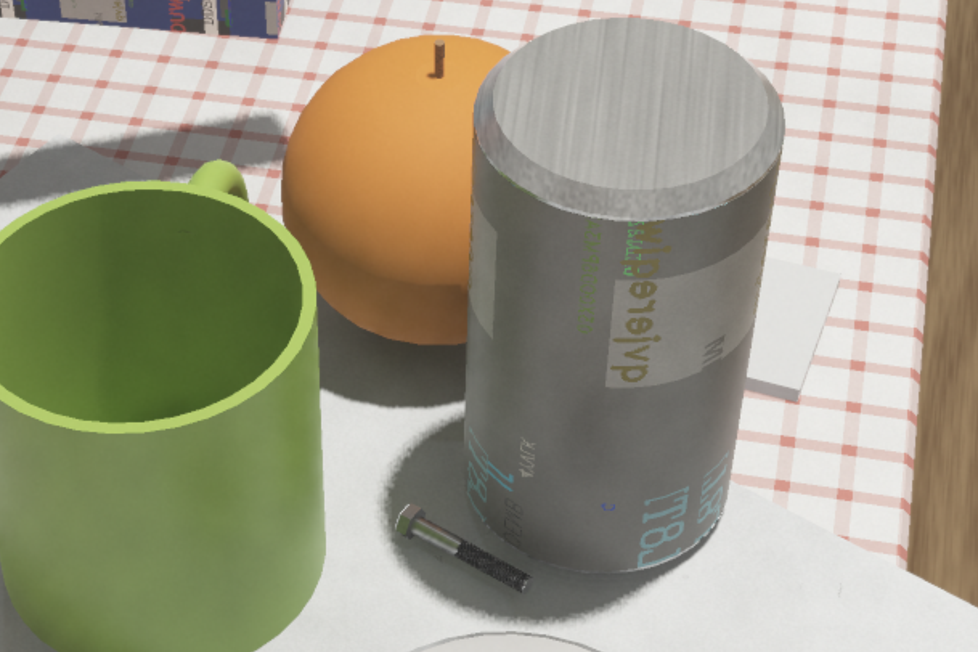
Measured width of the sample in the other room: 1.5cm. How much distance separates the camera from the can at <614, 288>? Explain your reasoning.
Actual span ≈ 6.3 cm
Edges: (469, 291), (758, 299)
Span in pixels = sqrt((758 - 469)^2 + (299 - 291)^2) = 289 px
Focal length ≈ 2260 px
Distance from the camera = focal length * actual span / span in pixels = 2260 * 6.3 / 289 = 49.3 cm
